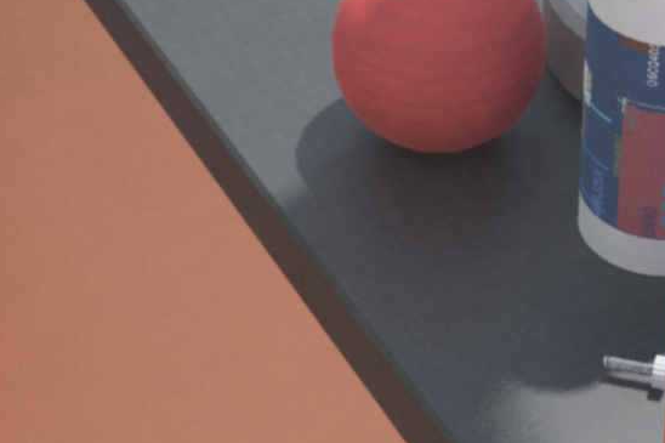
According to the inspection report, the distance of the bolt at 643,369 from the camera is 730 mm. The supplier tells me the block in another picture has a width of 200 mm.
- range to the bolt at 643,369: 730 mm
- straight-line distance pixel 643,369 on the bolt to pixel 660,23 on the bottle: 131 mm
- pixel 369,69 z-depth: 805 mm
